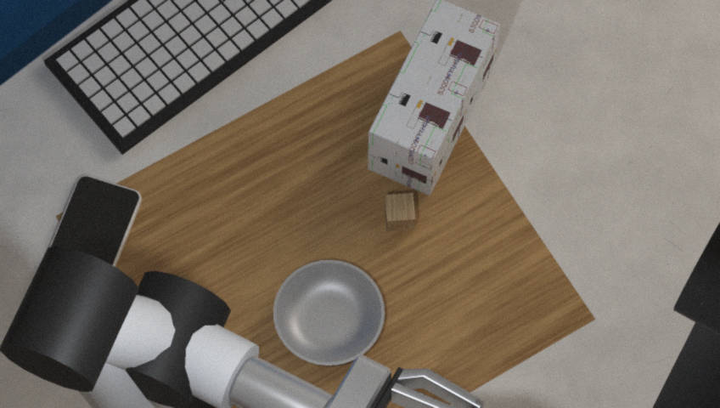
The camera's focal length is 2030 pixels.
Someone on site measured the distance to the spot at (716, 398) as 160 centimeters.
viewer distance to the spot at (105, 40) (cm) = 241
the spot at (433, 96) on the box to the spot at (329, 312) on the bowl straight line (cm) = 27
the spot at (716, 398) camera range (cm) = 160
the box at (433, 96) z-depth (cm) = 229
